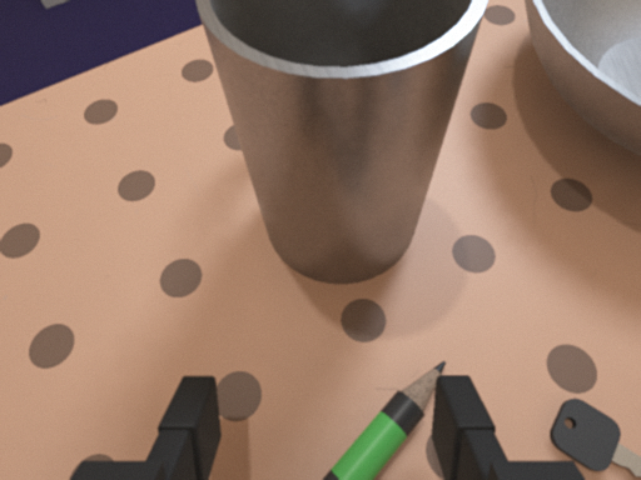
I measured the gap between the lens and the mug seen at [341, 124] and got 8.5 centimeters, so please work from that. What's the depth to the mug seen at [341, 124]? The depth is 8.5 centimeters.
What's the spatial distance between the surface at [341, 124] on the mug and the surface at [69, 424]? 12.9 centimeters
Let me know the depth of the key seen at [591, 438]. 13 centimeters from the camera.
